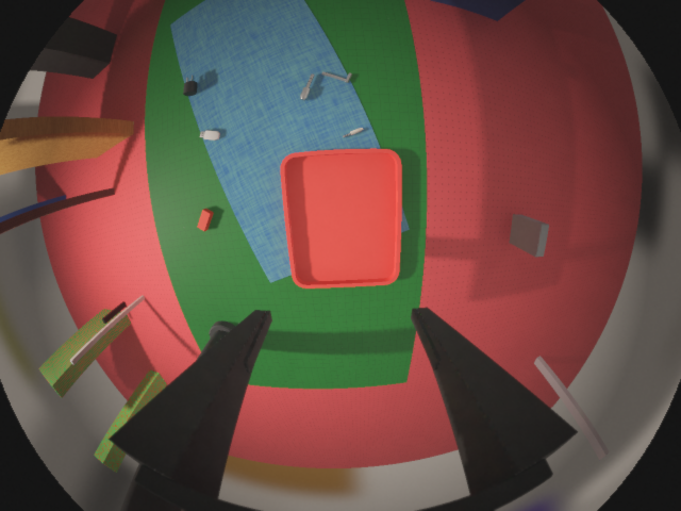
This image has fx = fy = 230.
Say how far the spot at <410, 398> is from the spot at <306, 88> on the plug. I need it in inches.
approximately 92.4 inches

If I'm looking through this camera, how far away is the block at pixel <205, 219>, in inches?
approximately 14.6 inches

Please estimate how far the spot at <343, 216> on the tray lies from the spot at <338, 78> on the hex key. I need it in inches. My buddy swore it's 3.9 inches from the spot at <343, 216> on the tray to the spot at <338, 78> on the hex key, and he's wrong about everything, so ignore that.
approximately 9.7 inches

